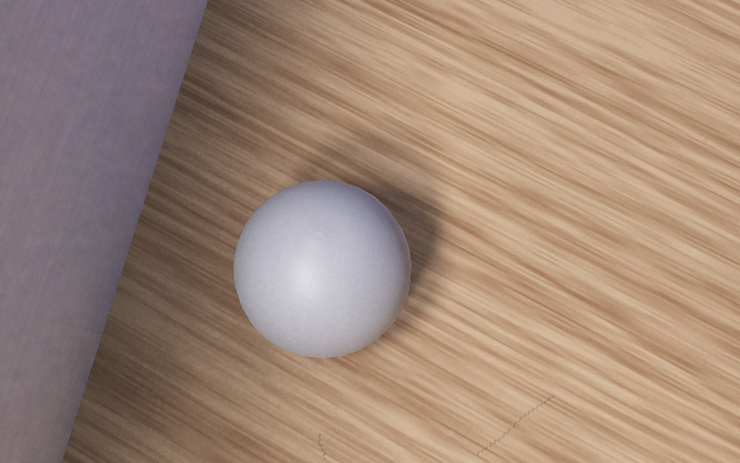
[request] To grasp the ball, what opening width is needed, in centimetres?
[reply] 5.5 cm
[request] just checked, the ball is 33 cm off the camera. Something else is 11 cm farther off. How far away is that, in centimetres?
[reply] 44 cm
